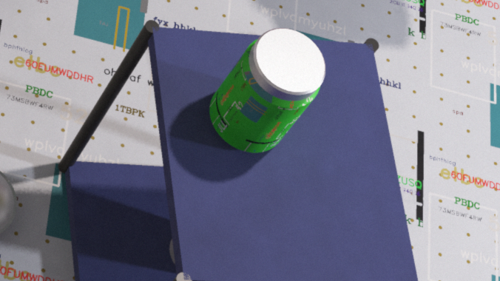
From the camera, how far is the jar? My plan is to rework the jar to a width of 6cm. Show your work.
Physical size ≈ 7.1 cm
Edge pixels: (235, 66), (300, 115)
Apparent size = √((300 - 235)² + (115 - 66)²) = 81 px
Focal length ≈ 1930 px
Depth = focal length × physical size / apparent size = 1930 × 7.1 / 81 = 169.2 cm
